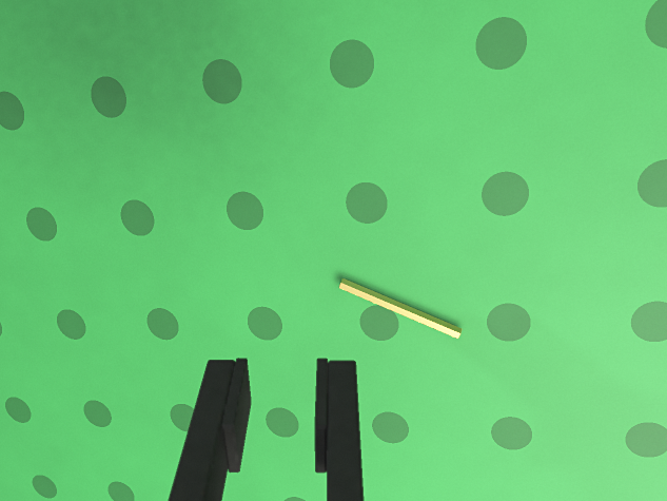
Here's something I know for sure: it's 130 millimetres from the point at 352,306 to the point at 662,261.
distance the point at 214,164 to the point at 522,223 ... 138 millimetres
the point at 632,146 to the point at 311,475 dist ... 223 millimetres
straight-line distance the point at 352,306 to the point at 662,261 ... 130 millimetres
